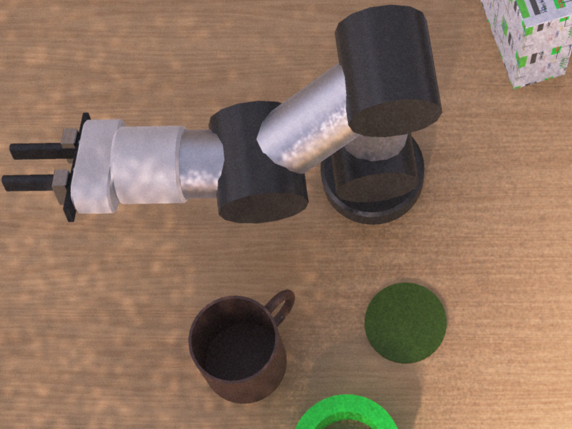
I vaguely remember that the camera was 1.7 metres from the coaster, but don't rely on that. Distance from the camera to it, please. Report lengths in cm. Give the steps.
Physical size ≈ 8.7 cm
Opposite edges: (365, 323), (446, 323)
Size in pixels = 446 − 365 = 81 px
Focal length ≈ 1370 px
Depth = focal length × physical size ÷ size in pixels = 1370 × 8.7 ÷ 81 = 147.1 cm
